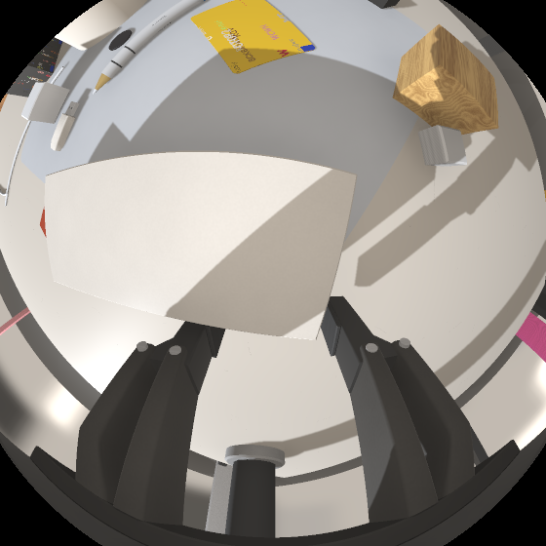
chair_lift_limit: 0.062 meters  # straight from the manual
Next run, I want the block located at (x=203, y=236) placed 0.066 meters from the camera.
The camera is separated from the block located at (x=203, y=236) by 0.055 meters.
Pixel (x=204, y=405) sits 0.166 meters from the camera.
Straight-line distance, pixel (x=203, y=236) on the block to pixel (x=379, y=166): 0.102 meters.
